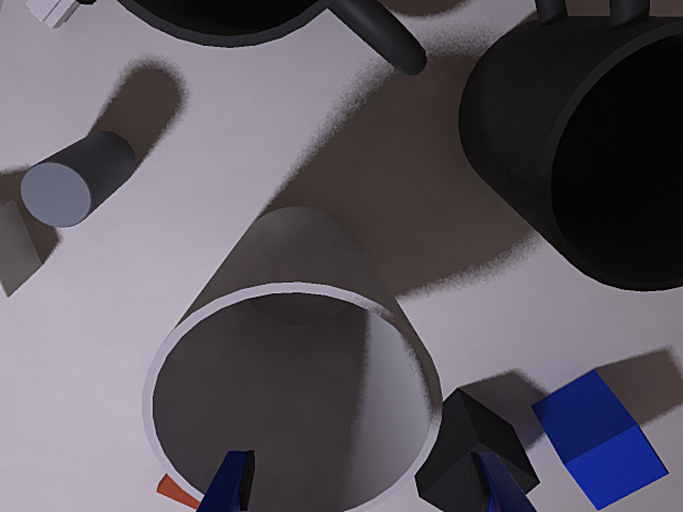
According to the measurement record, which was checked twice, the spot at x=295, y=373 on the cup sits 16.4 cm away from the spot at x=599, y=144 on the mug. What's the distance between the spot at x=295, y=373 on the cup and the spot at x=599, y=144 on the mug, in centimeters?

16.4 cm

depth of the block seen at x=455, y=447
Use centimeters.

27.1 cm

